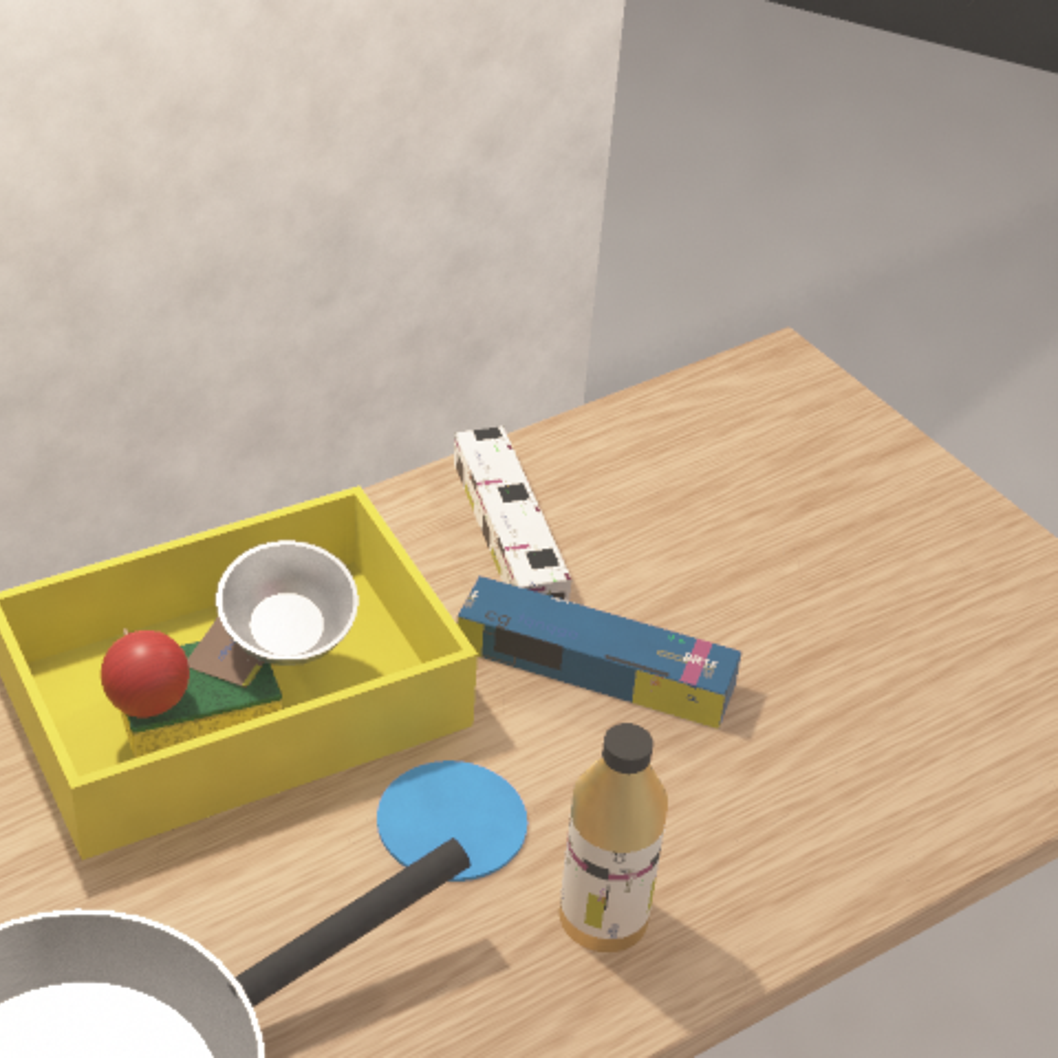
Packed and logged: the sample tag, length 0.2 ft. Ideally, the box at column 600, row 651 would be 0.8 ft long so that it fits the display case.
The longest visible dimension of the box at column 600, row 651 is 0.7 ft.
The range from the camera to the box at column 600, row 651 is 4.7 ft.
